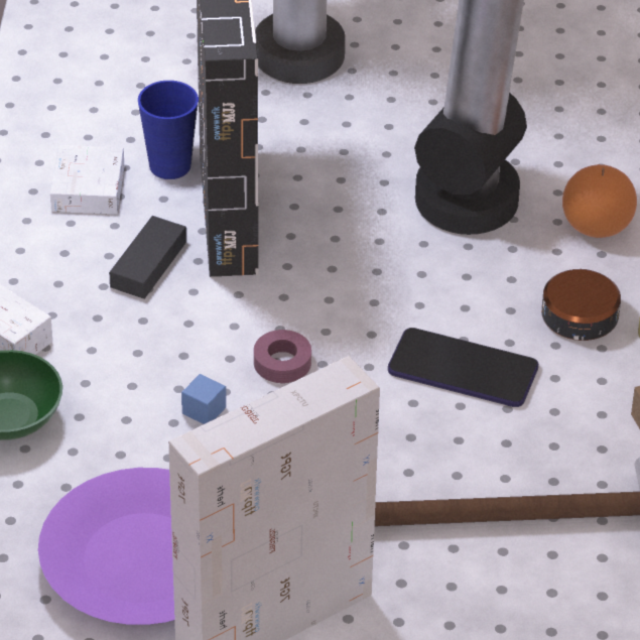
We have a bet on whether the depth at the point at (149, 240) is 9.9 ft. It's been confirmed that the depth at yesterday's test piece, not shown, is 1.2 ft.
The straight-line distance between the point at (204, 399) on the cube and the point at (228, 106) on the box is 1 ft.
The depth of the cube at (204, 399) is 9.5 ft.
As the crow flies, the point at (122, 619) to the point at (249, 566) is 0.6 ft.
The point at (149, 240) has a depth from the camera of 10.2 ft.
